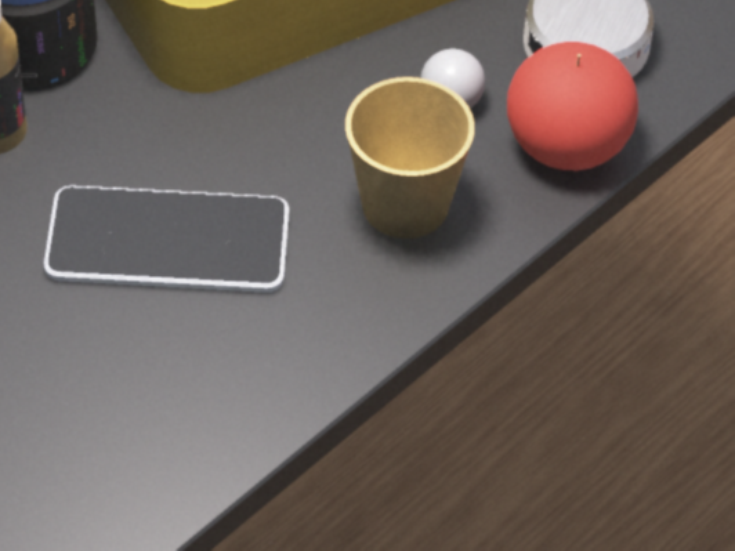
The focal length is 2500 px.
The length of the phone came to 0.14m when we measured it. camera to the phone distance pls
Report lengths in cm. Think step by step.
Actual span = 14.0 cm (from the question)
Endpoints: (50, 232), (285, 245)
Span in pixels = sqrt((285 - 50)^2 + (245 - 232)^2) = 235 px
Distance = focal length * actual span / span in pixels = 2500 * 14.0 / 235 = 148.9 cm
